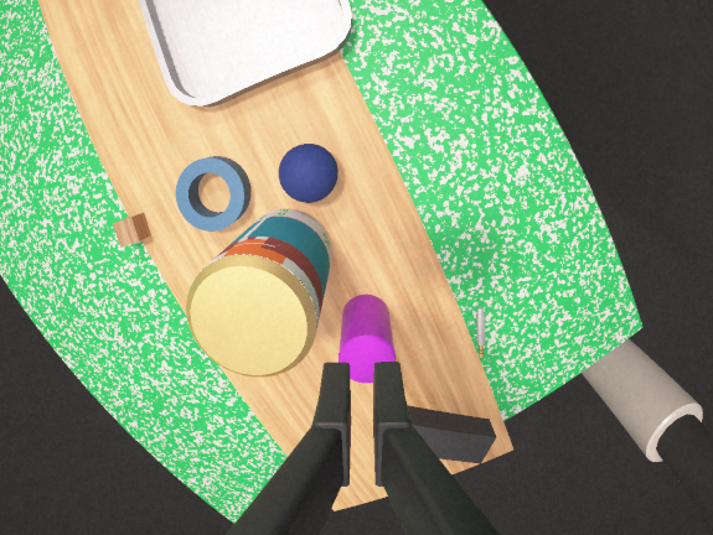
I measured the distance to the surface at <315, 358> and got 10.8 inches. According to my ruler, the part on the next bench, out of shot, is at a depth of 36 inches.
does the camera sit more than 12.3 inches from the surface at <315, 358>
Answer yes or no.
No

